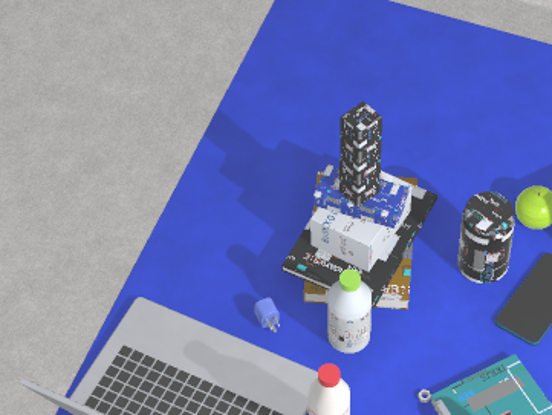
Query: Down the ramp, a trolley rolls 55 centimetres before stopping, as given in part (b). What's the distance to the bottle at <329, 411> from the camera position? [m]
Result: I'd estimate 2.38 meters.
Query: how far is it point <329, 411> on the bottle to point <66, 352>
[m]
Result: Somewhere around 1.36 meters.
